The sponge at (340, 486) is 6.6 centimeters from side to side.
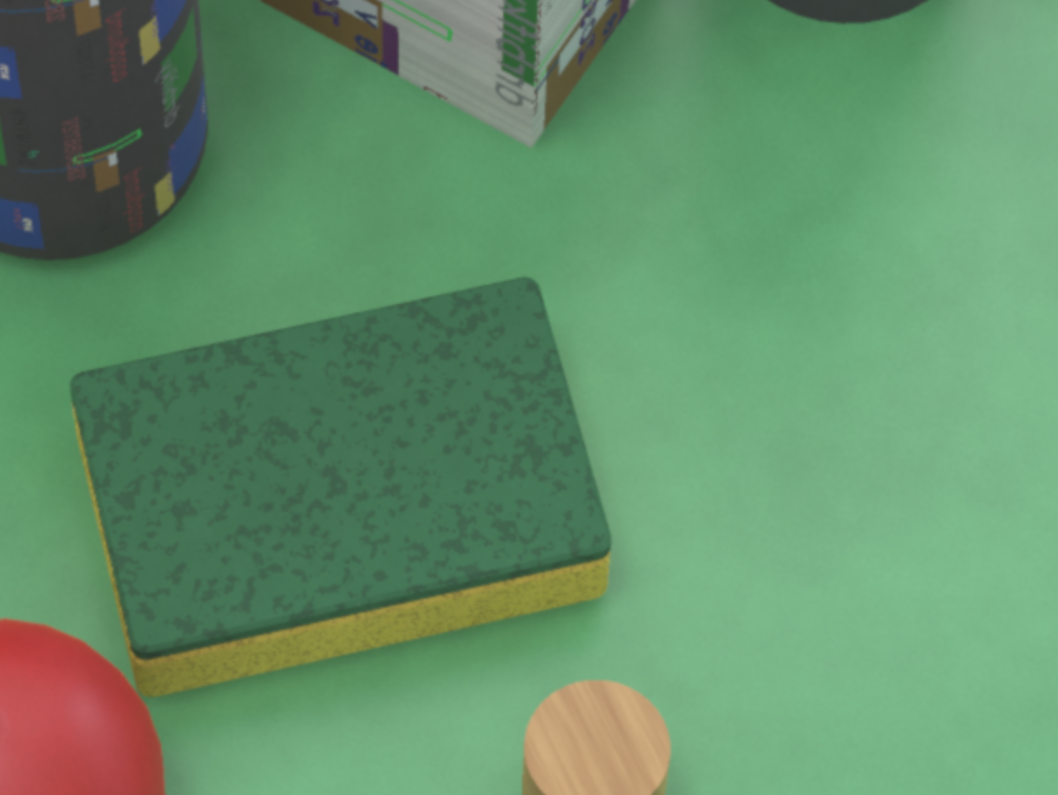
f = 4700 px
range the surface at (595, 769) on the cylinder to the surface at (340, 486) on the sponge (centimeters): 7.6
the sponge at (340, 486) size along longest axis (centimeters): 9.6
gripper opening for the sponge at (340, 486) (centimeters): 6.6
